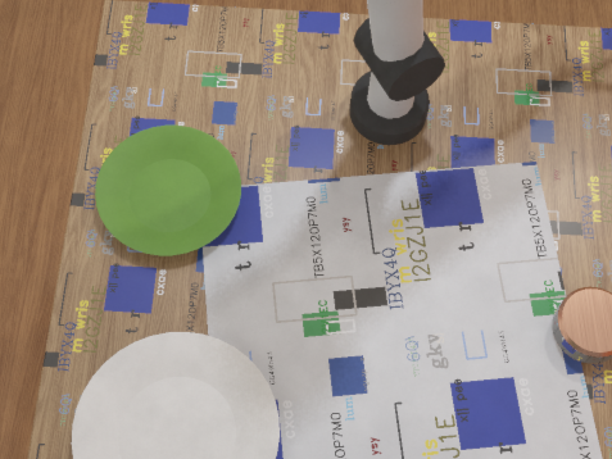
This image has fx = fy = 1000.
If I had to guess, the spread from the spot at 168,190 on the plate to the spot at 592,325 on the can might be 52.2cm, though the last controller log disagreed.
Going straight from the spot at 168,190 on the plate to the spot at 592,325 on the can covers 53cm.
